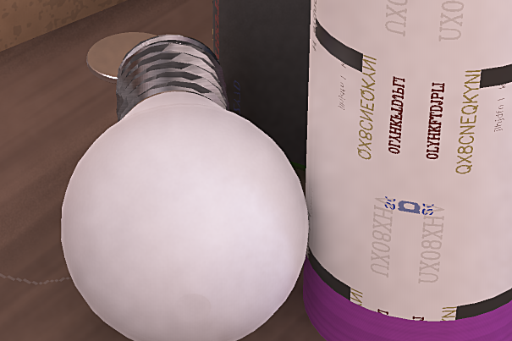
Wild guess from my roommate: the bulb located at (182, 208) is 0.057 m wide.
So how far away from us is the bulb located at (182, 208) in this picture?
0.277 m

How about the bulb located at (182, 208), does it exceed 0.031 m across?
Yes

